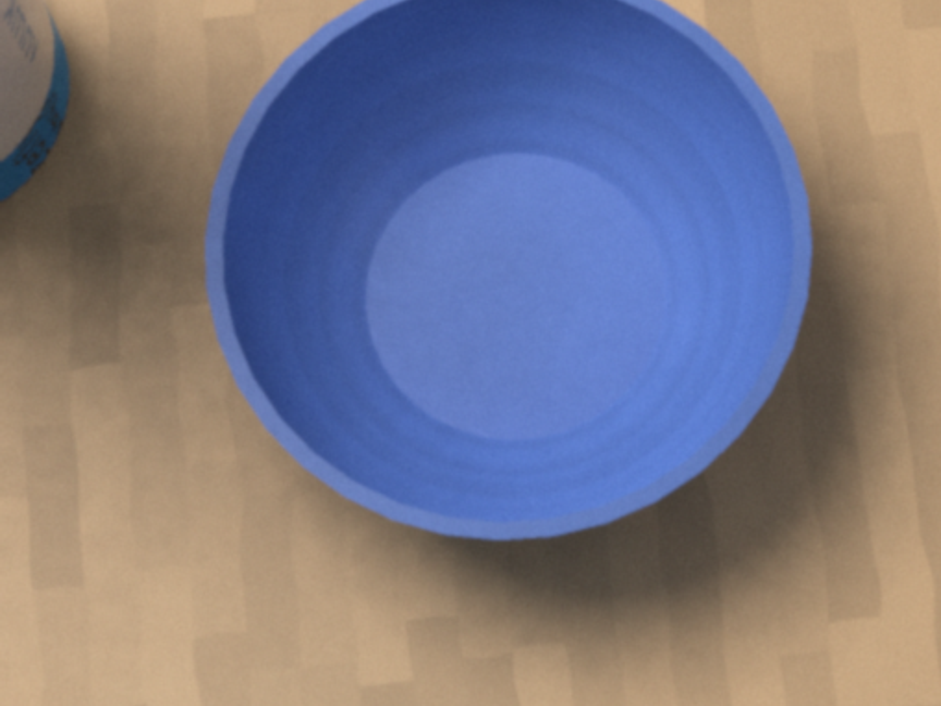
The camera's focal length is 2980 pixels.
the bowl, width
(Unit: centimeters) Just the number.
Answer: 10.2
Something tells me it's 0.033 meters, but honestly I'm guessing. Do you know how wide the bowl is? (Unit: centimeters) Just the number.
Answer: 10.2
